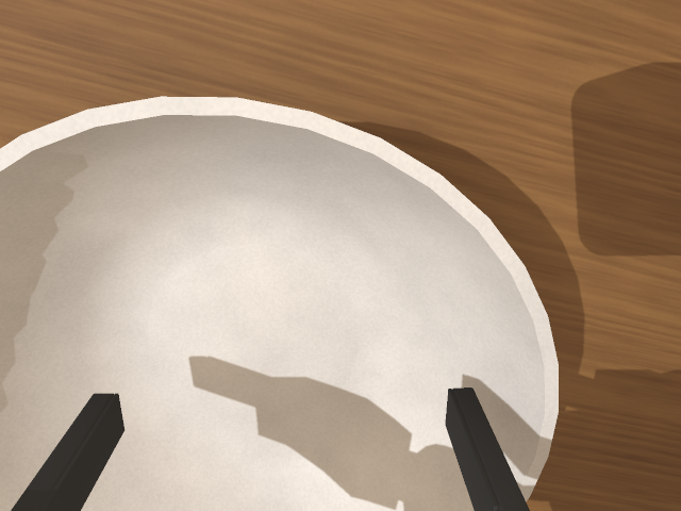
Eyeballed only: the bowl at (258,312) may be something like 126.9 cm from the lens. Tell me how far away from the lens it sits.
14.5 cm
